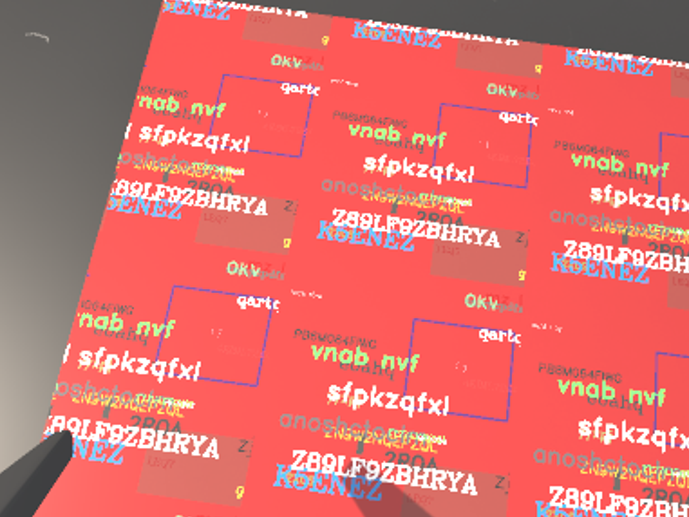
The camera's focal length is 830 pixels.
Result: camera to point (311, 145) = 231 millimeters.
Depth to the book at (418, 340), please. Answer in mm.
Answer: 215 millimeters
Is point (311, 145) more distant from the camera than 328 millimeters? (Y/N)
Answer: N
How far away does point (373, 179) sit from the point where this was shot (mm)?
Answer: 228 millimeters
